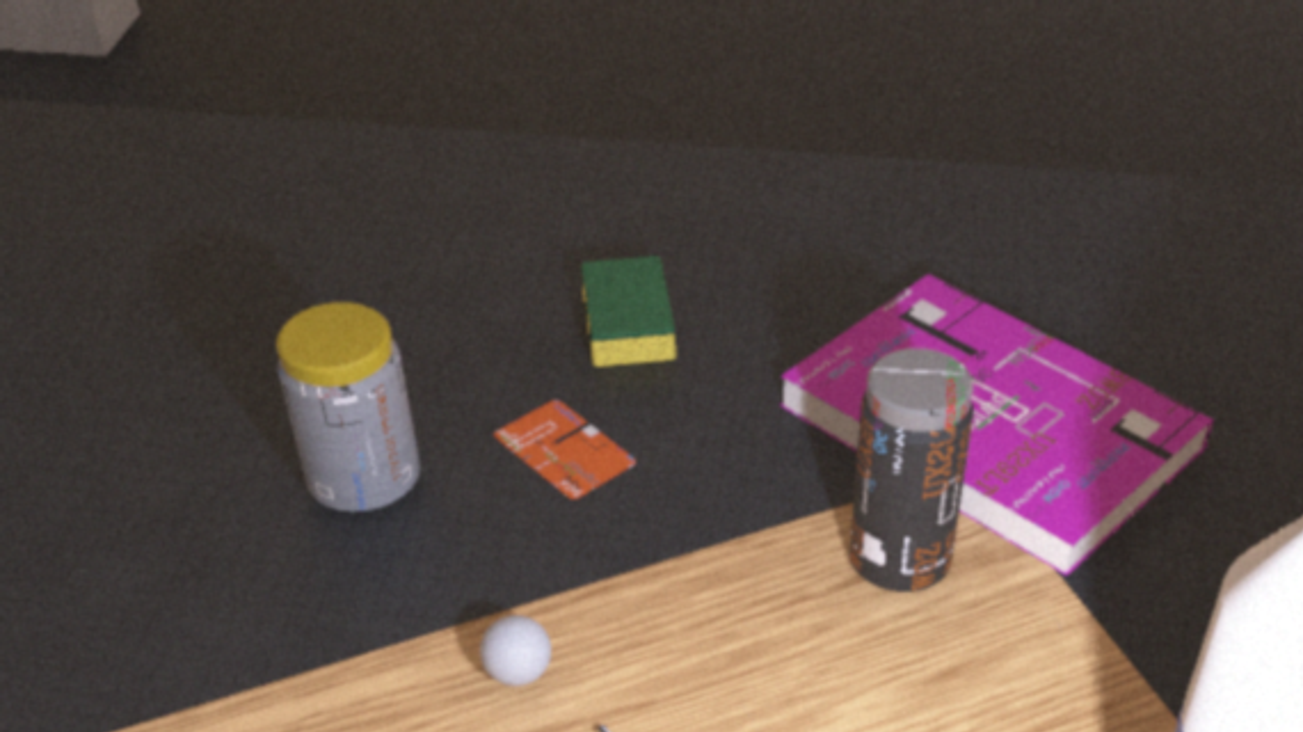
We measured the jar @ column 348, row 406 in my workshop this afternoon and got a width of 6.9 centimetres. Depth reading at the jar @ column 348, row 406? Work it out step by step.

Actual span ~ 6.9 cm (given)
Edge pixels: (290, 418), (404, 395)
Span in pixels = sqrt((404 - 290)**2 + (418 - 395)**2) = 116 px
Focal length ~ 1580 px
Depth = focal length * actual span / span in pixels = 1580 * 6.9 / 116 = 94.0 cm
